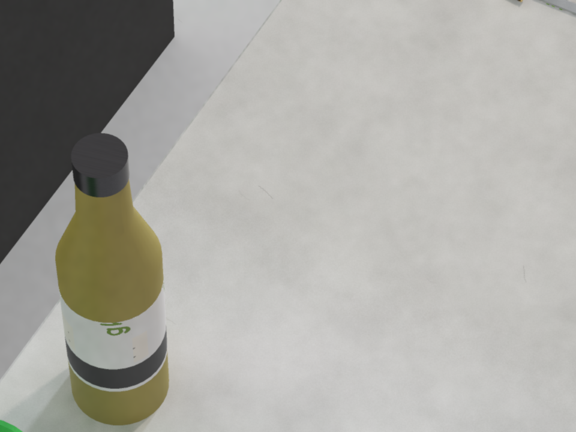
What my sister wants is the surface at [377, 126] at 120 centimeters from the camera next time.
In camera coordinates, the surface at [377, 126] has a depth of 142.1 centimeters.
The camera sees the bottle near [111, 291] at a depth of 116.8 centimeters.
